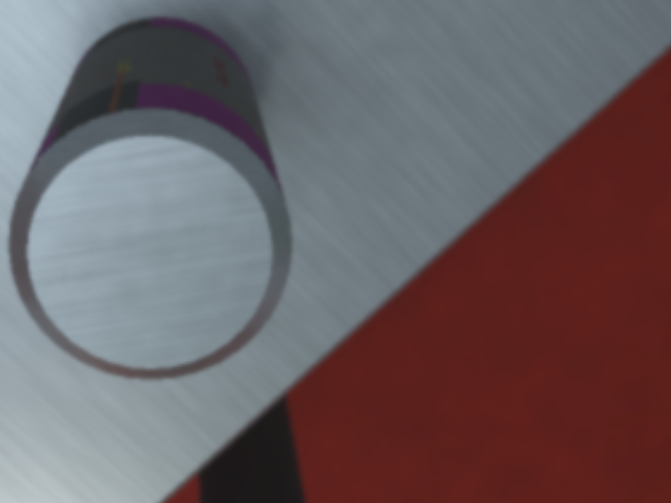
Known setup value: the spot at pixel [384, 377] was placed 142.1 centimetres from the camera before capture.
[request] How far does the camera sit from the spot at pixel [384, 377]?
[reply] 142.1 centimetres
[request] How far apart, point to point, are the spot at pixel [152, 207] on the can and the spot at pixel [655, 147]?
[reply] roughly 119.8 centimetres
